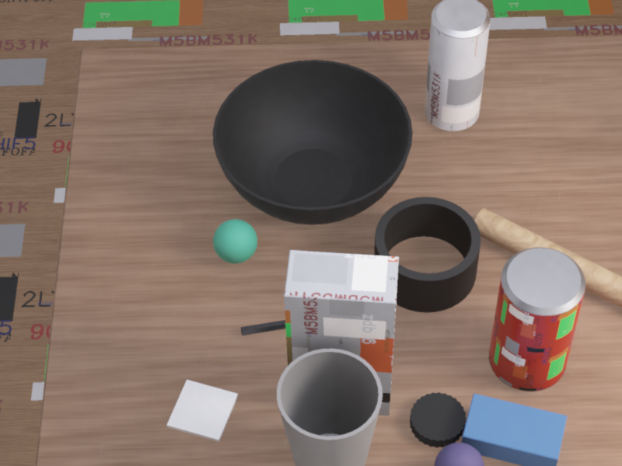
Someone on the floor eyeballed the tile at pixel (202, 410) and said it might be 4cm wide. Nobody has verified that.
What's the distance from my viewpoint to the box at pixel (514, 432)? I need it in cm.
113cm
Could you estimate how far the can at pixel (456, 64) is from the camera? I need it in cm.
128cm
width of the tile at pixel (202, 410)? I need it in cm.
5cm
